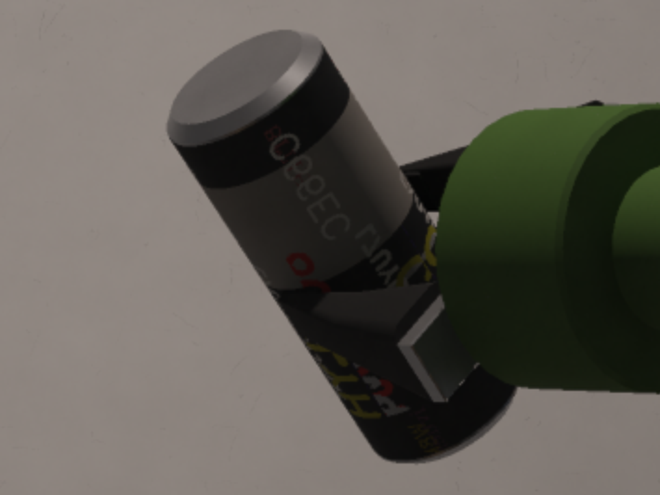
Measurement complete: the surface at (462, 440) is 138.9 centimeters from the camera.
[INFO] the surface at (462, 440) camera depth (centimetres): 138.9
